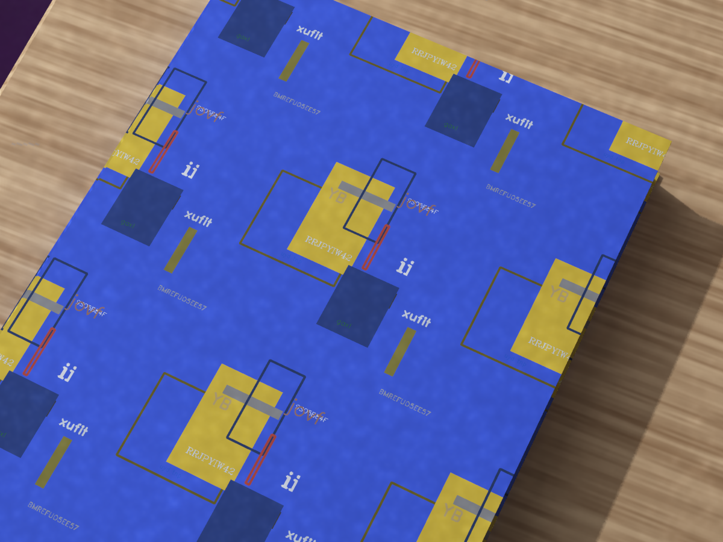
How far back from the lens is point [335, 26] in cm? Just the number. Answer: 39.4
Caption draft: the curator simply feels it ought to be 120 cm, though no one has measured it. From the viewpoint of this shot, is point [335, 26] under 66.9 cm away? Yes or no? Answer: Yes.
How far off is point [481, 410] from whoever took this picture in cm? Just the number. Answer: 35.1
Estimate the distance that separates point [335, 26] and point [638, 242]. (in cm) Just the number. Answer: 9.8
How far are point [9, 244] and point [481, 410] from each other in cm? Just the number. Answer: 13.3
